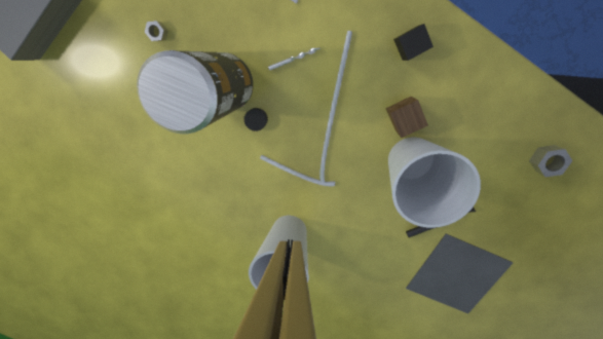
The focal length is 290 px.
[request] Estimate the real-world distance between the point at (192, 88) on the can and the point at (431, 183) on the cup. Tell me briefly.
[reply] My estimate is 27.6 centimetres.
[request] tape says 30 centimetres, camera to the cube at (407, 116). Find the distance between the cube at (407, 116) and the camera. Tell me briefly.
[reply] The answer is 30 centimetres.
